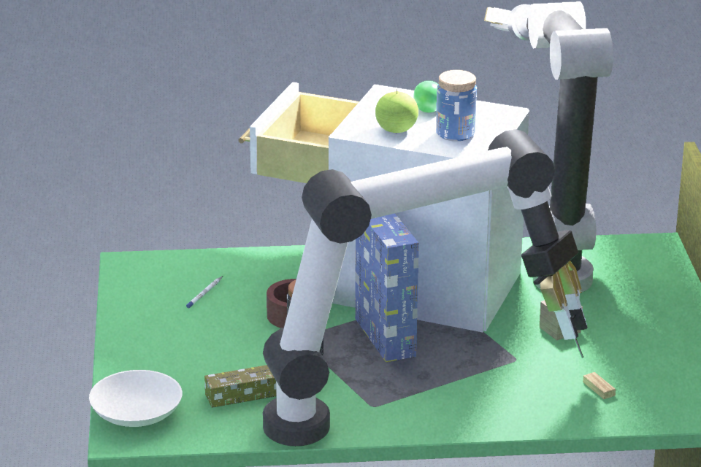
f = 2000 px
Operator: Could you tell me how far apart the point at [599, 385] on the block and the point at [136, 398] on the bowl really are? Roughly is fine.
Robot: ~0.8 meters.
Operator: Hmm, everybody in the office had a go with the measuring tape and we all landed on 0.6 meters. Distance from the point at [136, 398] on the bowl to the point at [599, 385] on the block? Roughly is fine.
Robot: 0.6 meters.
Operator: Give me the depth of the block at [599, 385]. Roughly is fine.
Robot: ~2.6 meters.
